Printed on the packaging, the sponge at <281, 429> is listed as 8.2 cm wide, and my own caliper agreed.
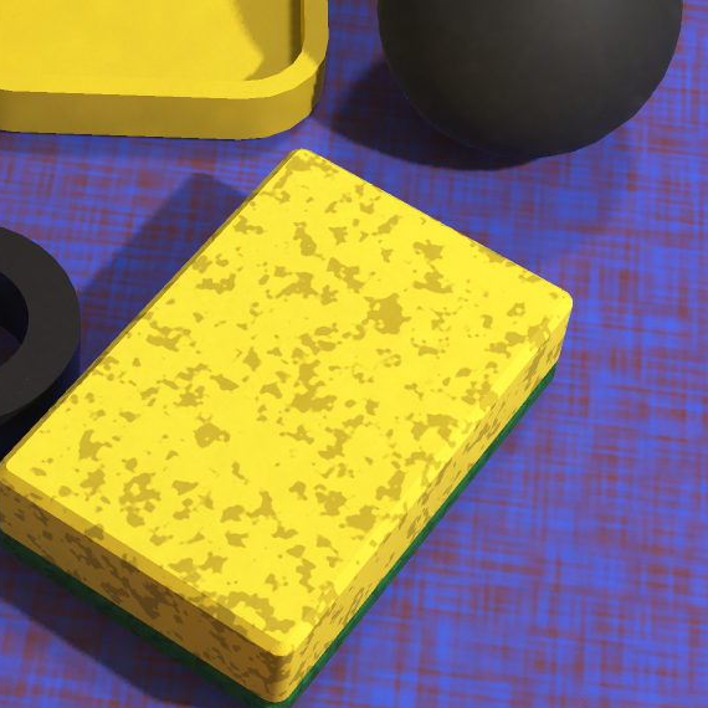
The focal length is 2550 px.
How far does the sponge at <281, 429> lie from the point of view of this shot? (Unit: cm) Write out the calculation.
Physical span ≈ 8.2 cm (given)
Edges: (144, 309), (428, 534)
Apparent span = √((428 - 144)² + (534 - 309)²) = 362 px
Depth = focal length × physical span / apparent span = 2550 × 8.2 / 362 = 57.8 cm
